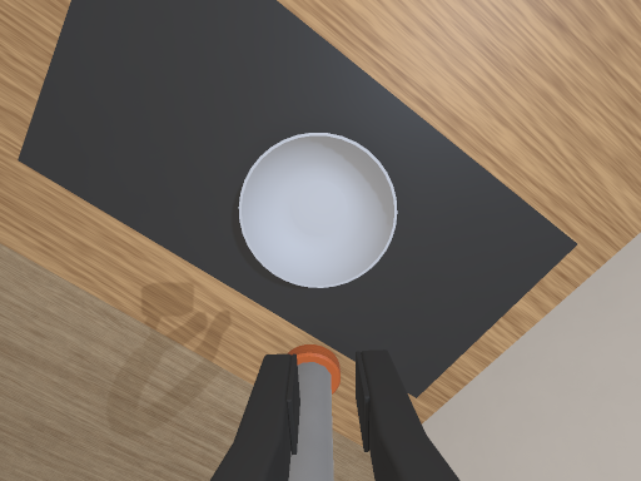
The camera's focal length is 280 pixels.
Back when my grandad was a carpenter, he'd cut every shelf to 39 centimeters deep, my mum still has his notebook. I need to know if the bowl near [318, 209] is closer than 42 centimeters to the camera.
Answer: yes
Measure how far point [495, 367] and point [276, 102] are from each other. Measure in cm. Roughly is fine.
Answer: 65 centimeters
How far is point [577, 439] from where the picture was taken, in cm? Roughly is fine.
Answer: 42 centimeters
